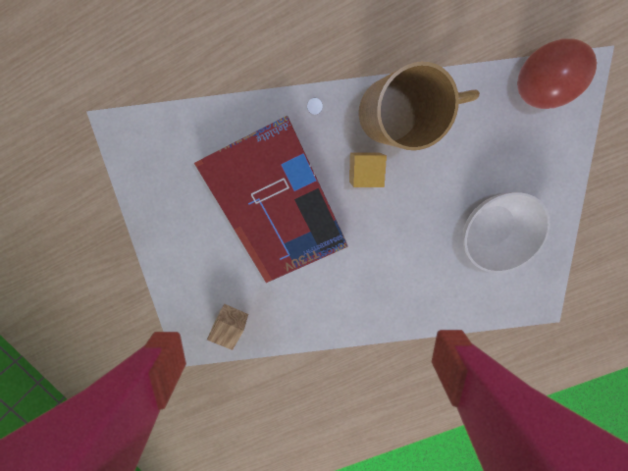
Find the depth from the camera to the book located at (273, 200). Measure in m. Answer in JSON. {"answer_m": 0.376}
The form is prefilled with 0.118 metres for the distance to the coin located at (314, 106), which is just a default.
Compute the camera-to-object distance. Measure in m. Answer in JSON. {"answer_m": 0.36}
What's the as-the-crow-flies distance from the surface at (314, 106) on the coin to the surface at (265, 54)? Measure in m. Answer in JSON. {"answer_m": 0.077}
